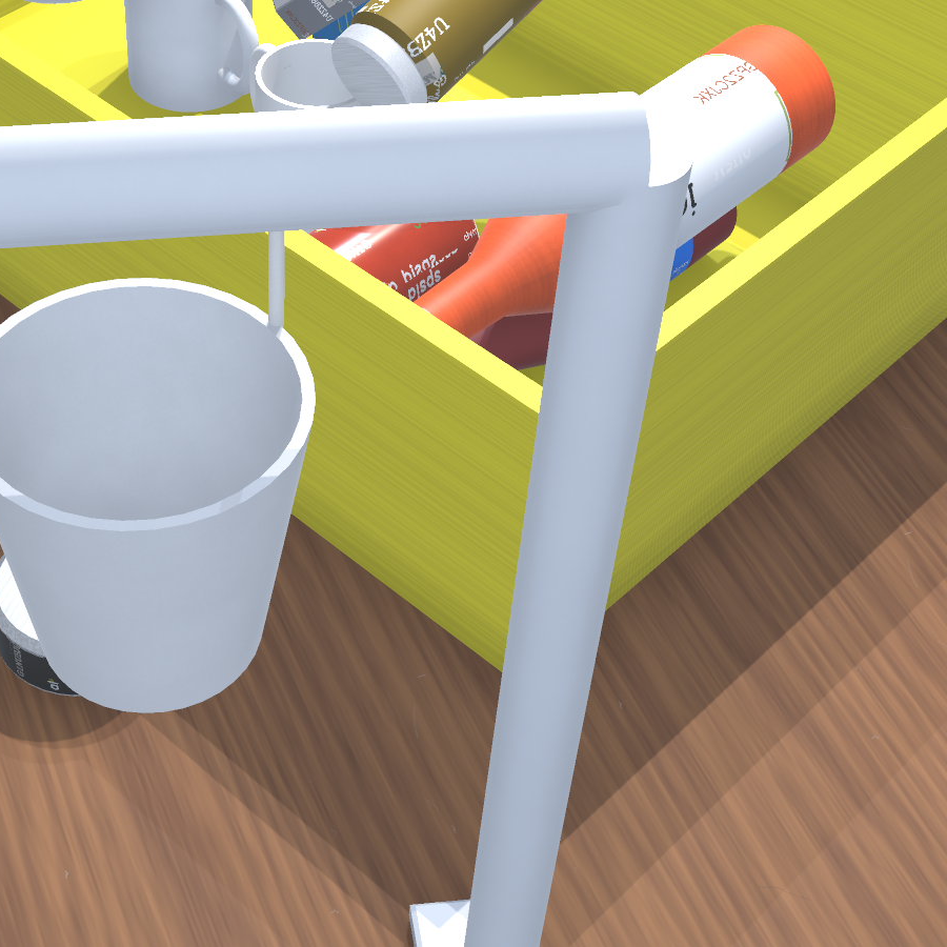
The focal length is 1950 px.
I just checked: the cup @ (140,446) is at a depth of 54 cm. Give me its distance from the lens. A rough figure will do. You said it's 54 cm.
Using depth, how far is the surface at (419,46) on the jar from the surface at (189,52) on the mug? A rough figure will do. Straight line: 23 cm.
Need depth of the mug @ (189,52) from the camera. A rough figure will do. That's 127 cm.
